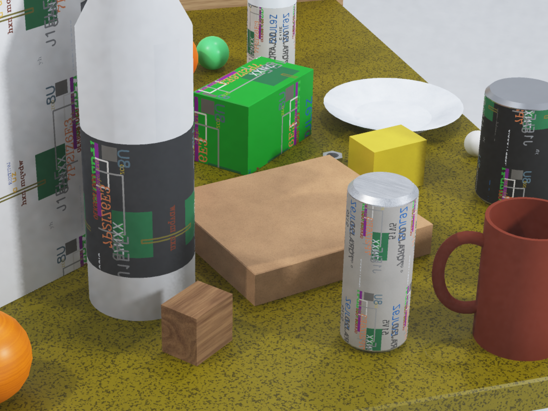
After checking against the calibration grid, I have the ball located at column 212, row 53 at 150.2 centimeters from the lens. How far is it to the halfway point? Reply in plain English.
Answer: That would be 75.1 centimeters.
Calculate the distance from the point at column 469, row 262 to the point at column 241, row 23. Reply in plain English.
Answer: Between the point at column 469, row 262 and the point at column 241, row 23, the distance is 67.1 centimeters.
